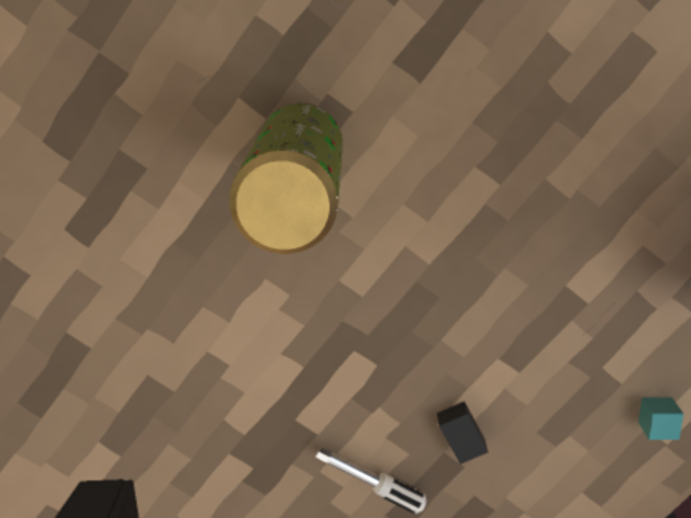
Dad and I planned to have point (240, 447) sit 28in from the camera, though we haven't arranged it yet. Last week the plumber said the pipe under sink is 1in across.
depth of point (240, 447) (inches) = 23
